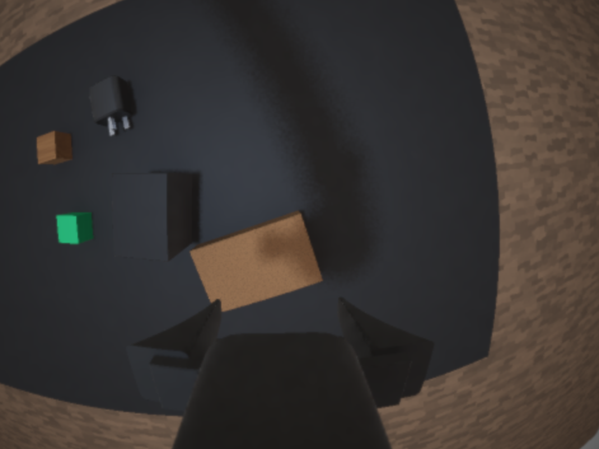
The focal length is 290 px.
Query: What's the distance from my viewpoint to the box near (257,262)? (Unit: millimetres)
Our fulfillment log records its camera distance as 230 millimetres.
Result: The distance between the lens and the box near (257,262) is 230 mm.
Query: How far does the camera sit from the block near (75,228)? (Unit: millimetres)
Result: The z-distance from the camera to the block near (75,228) is 211 mm.
